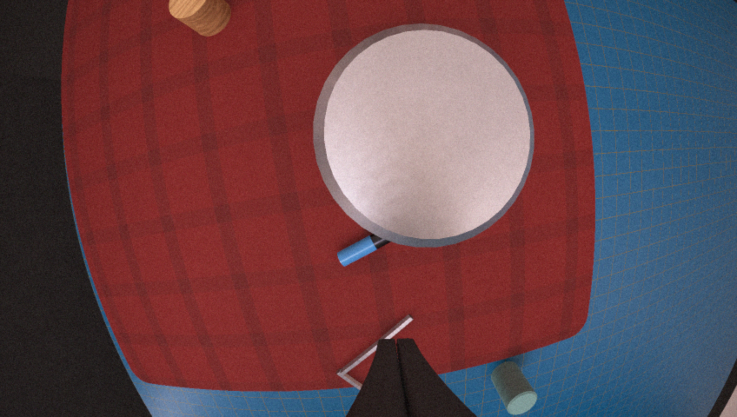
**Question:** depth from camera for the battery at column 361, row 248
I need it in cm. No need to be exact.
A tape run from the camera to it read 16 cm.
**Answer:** 16

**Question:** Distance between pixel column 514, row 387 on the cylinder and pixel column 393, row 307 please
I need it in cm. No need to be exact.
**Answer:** 9

